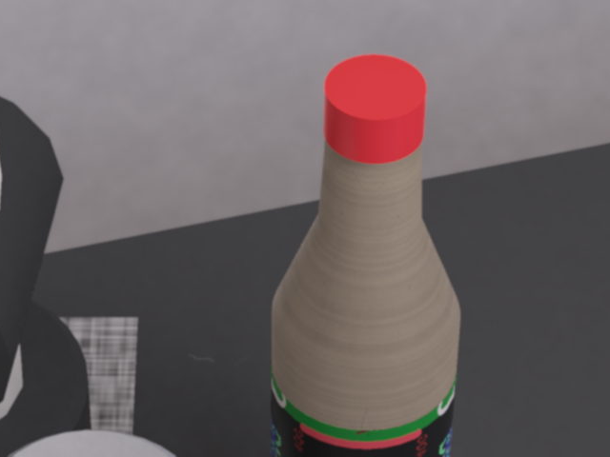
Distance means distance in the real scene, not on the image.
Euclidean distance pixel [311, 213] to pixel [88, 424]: 15.9 centimeters
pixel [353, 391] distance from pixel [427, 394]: 2.6 centimeters
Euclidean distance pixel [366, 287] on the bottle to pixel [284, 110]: 68.1 centimeters
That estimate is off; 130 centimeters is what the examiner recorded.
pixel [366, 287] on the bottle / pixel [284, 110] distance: 130 centimeters
